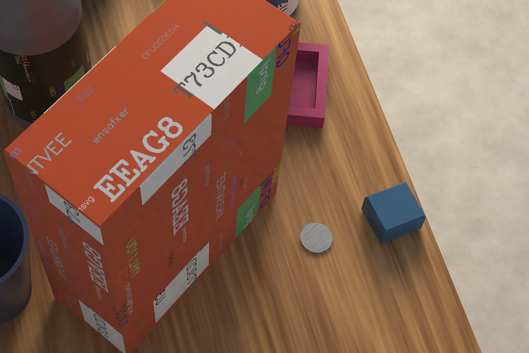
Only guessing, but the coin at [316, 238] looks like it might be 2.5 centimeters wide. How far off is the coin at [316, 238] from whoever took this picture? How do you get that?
Actual size ≈ 2.2 cm
Edges: (299, 238), (332, 238)
Apparent size = 332 - 299 = 33 px
Focal length ≈ 1000 px
Distance = focal length · actual size / apparent size = 1000 · 2.2 / 33 = 66.7 cm
